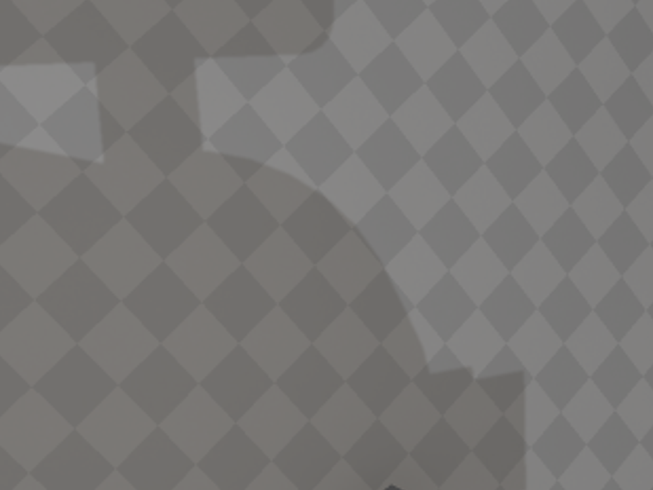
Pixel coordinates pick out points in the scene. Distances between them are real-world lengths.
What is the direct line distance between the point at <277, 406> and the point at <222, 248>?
3 centimetres
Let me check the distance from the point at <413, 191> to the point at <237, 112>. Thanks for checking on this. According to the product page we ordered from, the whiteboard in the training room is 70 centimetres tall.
4 centimetres
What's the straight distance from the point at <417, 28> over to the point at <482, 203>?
4 centimetres
